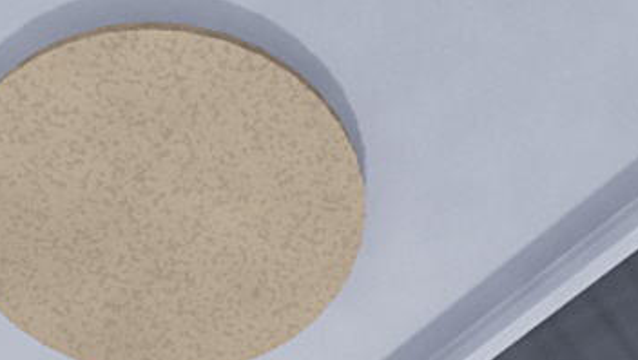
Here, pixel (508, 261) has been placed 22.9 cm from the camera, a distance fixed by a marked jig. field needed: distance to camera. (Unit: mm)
229mm
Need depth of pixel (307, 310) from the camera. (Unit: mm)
227mm
